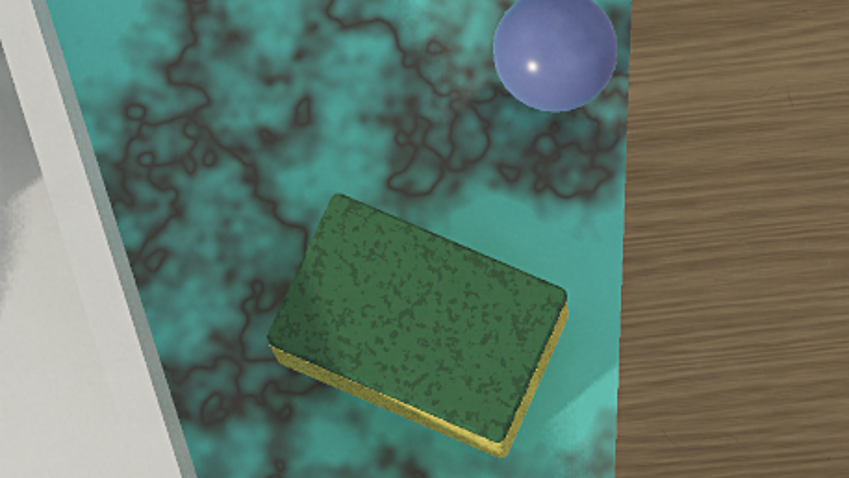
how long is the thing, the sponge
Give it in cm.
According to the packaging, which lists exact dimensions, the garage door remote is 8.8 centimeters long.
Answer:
8.8 centimeters or so.
